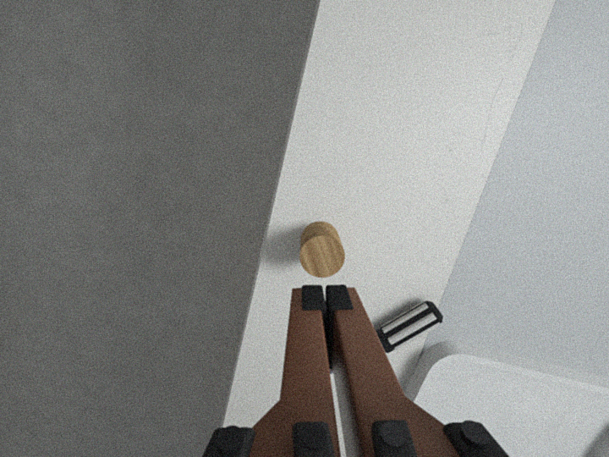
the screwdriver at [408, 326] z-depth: 21cm
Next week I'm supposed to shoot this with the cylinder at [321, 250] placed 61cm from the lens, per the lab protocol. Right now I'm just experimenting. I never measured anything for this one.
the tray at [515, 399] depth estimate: 25cm
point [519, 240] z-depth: 21cm
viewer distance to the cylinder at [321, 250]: 18cm
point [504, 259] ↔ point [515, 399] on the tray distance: 14cm
